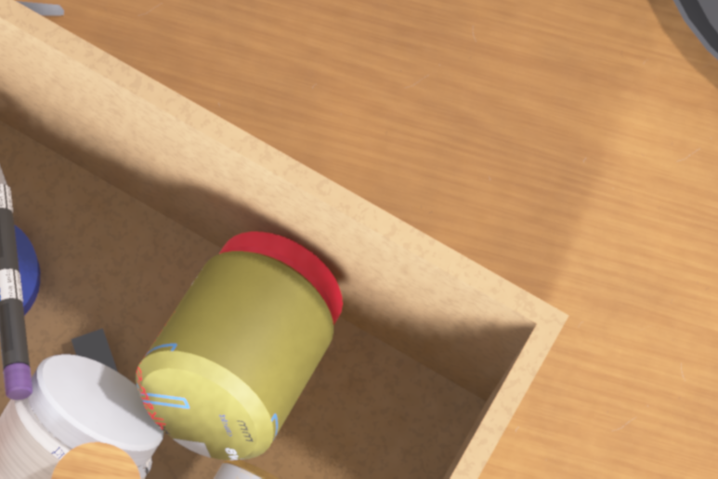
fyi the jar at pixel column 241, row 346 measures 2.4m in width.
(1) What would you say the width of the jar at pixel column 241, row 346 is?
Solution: That 2.4m doesn't fit this picture. I'd estimate 0.073m.
